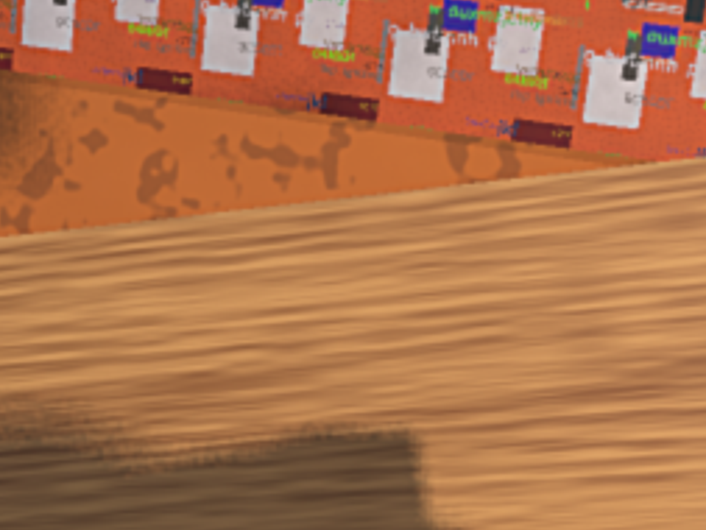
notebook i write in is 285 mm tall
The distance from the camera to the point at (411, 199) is 215 mm.
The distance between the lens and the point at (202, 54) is 1186 mm.
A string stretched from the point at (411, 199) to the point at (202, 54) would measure 1008 mm.
